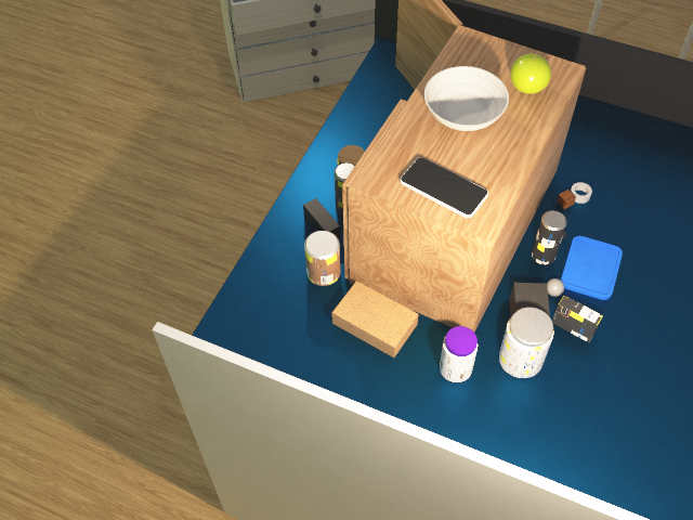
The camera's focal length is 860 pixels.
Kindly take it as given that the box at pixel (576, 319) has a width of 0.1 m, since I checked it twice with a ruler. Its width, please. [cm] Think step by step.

Real size = 10.0 cm (given)
There's nothing to calculate: the width is 10.0 cm.
